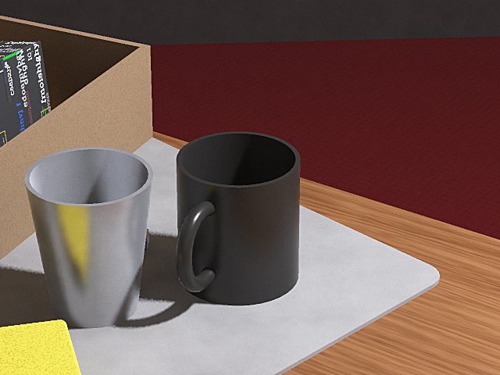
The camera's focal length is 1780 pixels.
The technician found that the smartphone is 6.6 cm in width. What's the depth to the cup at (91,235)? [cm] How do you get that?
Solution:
True size ≈ 6.7 cm
Endpoints: (39, 247), (146, 226)
Size in pixels = sqrt((146 - 39)^2 + (247 - 226)^2) = 109 px
Distance from the camera = focal length * true size / size in pixels = 1780 * 6.7 / 109 = 109.4 cm
